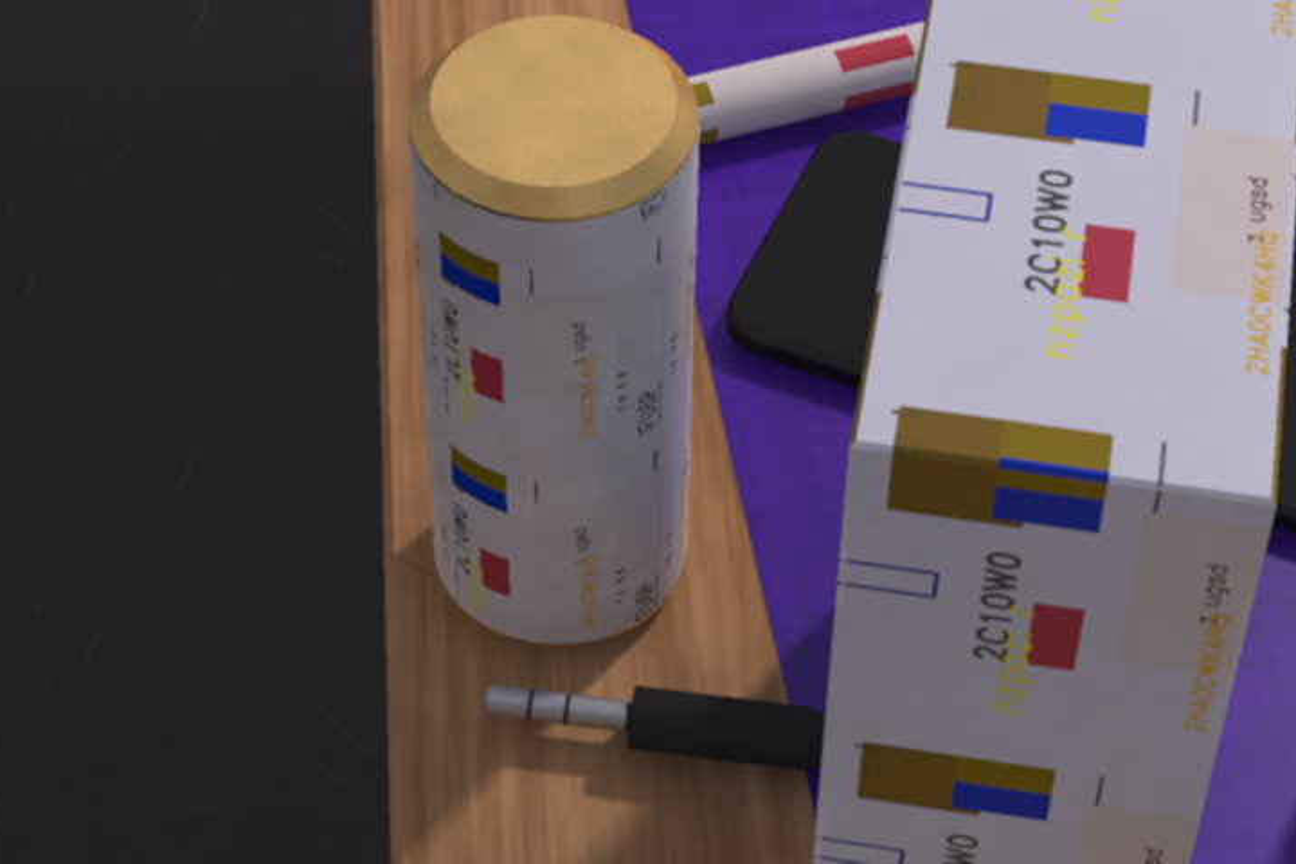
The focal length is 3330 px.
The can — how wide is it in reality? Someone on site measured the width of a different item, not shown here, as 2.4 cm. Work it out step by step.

Distance ~ 63.5 cm
Opposite edges: (422, 331), (692, 331)
Span in the image = 692 - 422 = 270 px
True span = distance * span in the image / focal length = 63.5 * 270 / 3330 = 5.1 cm
